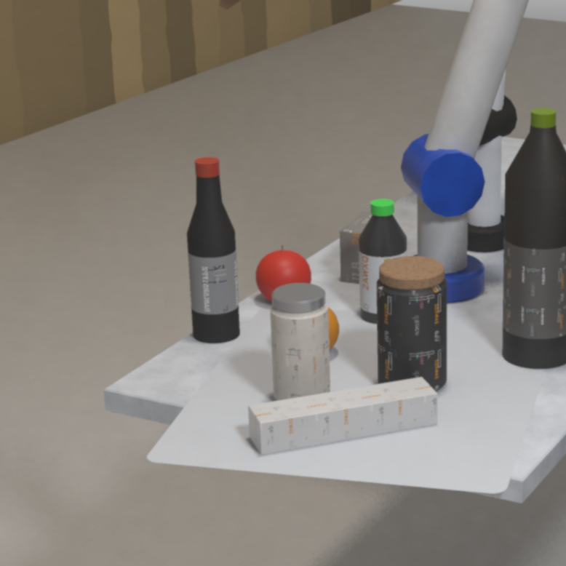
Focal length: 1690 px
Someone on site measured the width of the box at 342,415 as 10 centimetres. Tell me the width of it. 10 centimetres.
